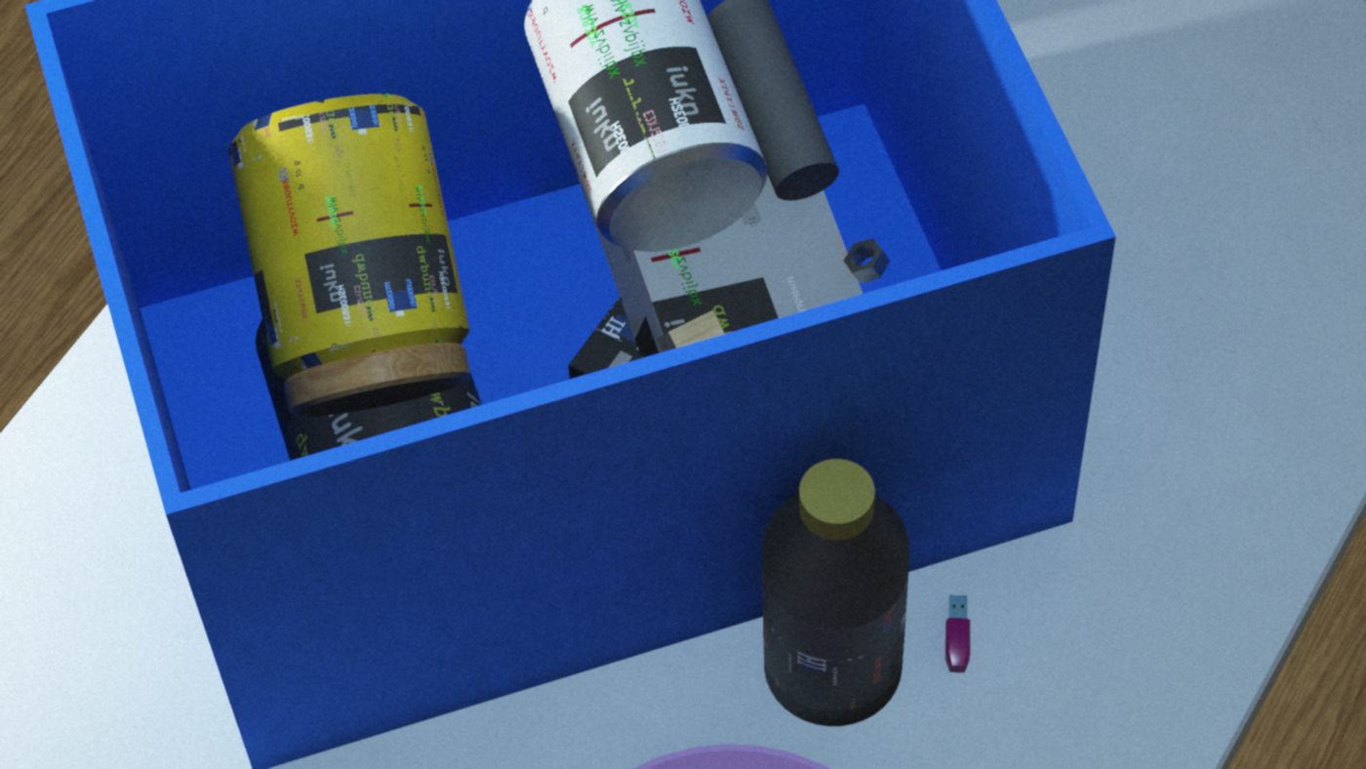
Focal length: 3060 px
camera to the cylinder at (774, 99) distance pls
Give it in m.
~1.31 m

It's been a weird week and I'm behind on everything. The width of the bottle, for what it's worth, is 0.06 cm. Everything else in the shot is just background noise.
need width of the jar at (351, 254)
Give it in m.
~0.08 m

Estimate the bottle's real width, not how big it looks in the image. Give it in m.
That 0.06 cm doesn't fit this picture. I'd estimate 0.06 m.

